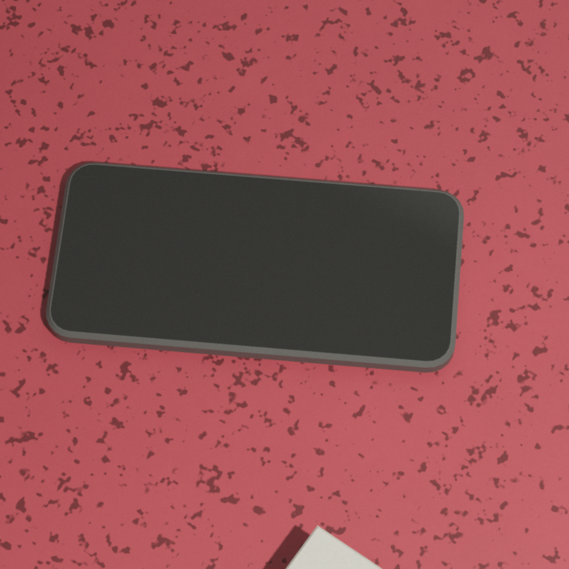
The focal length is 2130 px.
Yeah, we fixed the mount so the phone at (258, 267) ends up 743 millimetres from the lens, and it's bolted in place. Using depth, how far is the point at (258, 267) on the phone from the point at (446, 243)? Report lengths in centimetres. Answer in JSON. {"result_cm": 6.7}
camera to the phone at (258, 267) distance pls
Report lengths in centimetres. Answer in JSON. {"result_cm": 74.3}
